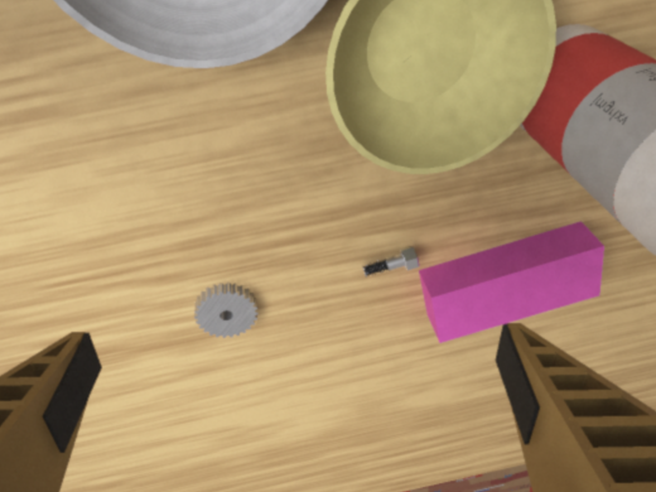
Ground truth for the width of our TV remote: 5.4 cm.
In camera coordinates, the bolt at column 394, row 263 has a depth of 32.7 cm.
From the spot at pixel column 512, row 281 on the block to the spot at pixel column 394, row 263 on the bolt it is 7.1 cm.
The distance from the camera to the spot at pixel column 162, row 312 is 33.3 cm.
